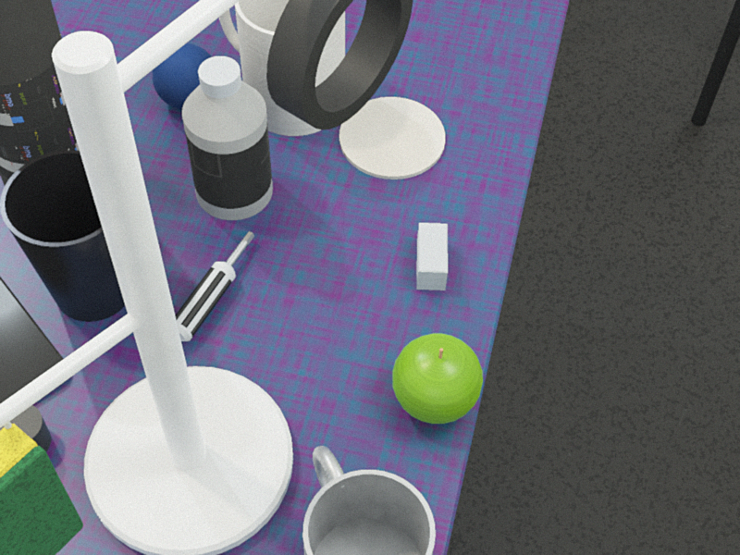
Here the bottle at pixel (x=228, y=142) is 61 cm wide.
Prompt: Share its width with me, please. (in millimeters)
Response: I think there's been a mix-up: it looks like 61 mm, not 61 cm.

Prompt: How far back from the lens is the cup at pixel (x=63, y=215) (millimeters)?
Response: 829 mm

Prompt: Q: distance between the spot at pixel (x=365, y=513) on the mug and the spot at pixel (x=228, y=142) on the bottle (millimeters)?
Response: 289 mm

